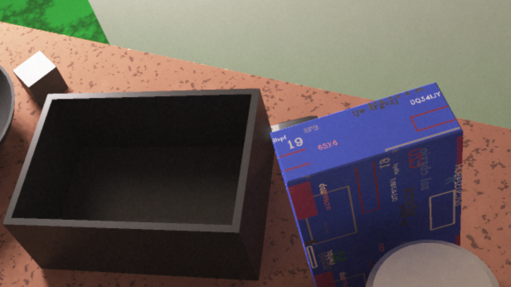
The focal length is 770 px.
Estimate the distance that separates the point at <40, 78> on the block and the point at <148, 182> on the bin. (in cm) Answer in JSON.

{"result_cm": 14.9}

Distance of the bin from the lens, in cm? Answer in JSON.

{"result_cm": 62.5}

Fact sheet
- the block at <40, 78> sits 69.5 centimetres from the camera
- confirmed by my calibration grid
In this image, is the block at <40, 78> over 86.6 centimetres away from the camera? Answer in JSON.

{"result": false}

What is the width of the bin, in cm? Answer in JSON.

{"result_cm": 18.8}

